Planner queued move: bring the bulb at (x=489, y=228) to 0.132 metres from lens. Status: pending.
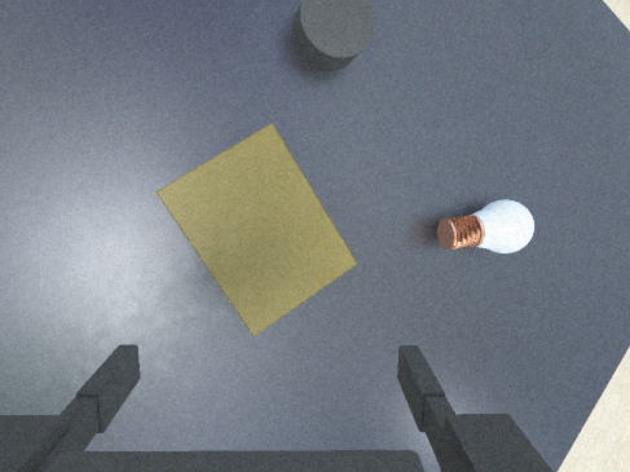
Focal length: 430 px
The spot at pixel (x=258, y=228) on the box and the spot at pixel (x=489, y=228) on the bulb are 0.176 metres apart.
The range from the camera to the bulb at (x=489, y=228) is 0.333 metres.
